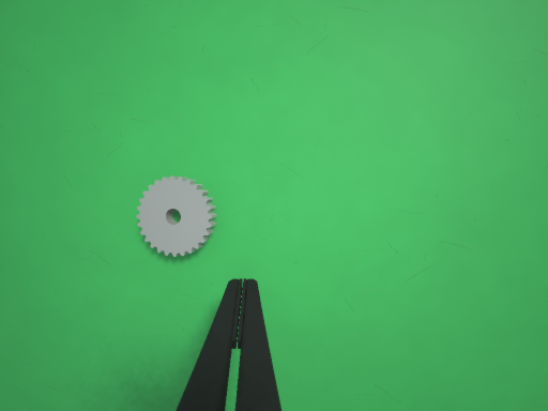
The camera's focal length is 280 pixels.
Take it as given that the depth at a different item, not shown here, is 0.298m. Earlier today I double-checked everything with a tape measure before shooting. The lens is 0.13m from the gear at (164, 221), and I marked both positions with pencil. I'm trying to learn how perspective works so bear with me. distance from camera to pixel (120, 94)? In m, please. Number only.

0.137

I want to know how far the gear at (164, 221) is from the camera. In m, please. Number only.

0.13

